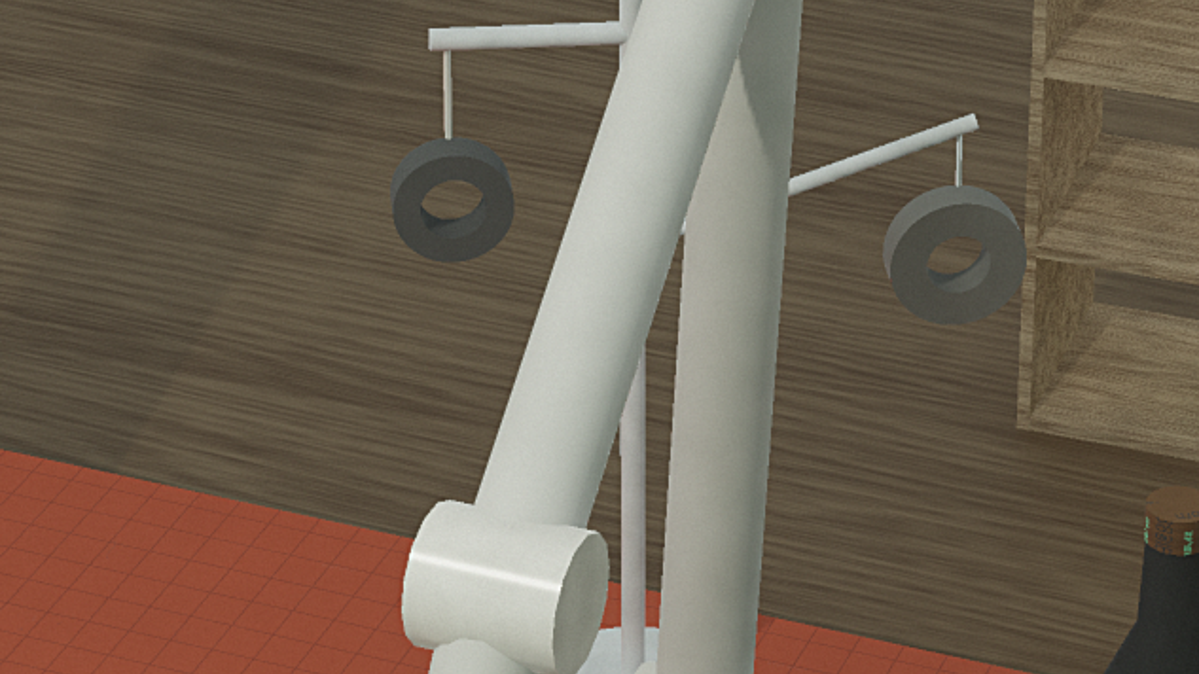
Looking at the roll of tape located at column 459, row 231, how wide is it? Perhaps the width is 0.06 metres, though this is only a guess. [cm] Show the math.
Distance ≈ 237.4 cm
Endpoints: (392, 208), (512, 191)
Apparent span = √((512 - 392)² + (208 - 191)²) = 121 px
Focal length ≈ 4930 px
Physical span = distance · apparent span / focal length = 237.4 · 121 / 4930 = 5.8 cm
